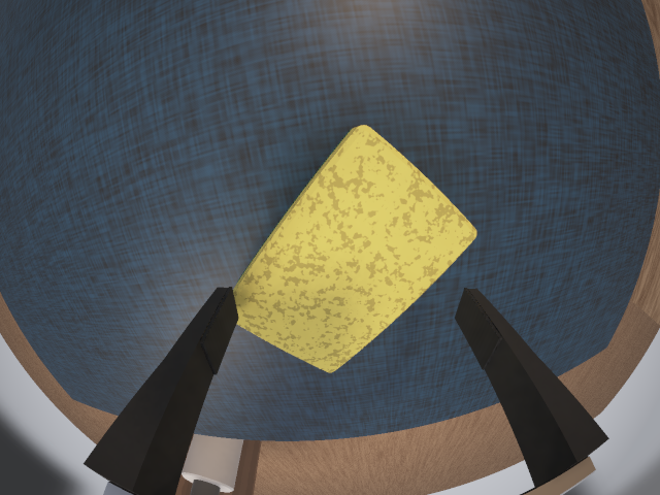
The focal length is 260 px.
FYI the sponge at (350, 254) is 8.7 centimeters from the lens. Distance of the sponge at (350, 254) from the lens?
8.7 centimeters
